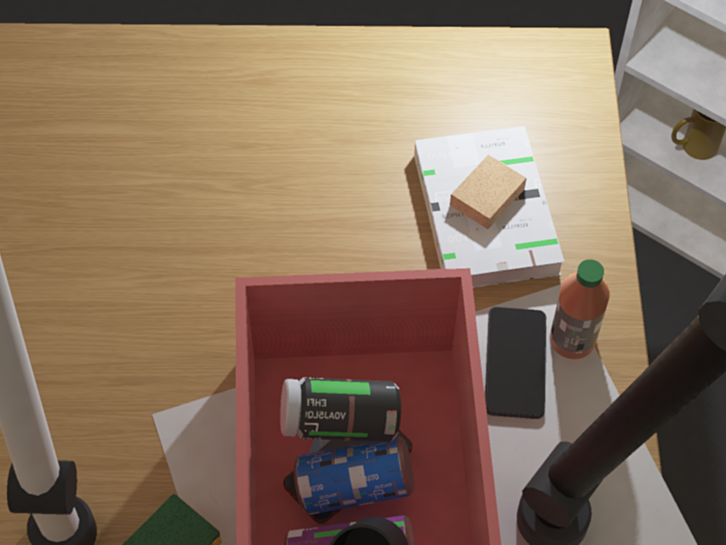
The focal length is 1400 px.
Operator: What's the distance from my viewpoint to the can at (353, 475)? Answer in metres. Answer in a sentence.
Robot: The can at (353, 475) has a depth from the camera of 1.5 m.
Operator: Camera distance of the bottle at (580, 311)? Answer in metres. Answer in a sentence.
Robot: Relative to the camera, the bottle at (580, 311) sits at a depth of 1.59 m.
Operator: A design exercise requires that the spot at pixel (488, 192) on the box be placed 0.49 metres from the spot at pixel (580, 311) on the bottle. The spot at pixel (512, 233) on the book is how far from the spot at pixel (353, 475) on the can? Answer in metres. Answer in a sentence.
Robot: As the crow flies, the spot at pixel (353, 475) on the can to the spot at pixel (512, 233) on the book is 0.41 m.
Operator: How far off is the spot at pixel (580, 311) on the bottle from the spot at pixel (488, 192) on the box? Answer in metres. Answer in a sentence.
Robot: The spot at pixel (488, 192) on the box and the spot at pixel (580, 311) on the bottle are 0.23 m apart.
